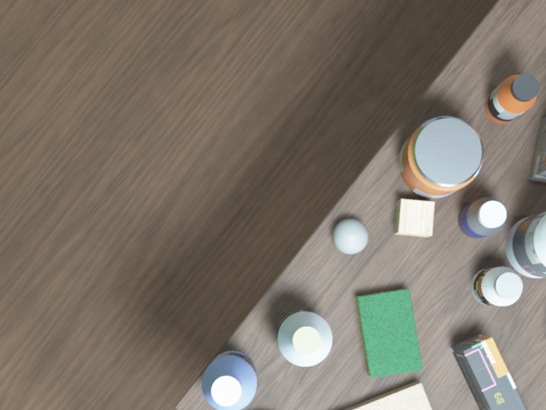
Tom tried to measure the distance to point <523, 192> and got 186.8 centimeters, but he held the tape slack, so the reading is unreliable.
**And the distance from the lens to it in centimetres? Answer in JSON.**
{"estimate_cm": 142.5}

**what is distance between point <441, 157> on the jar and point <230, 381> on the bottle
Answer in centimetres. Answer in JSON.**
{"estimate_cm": 35.4}

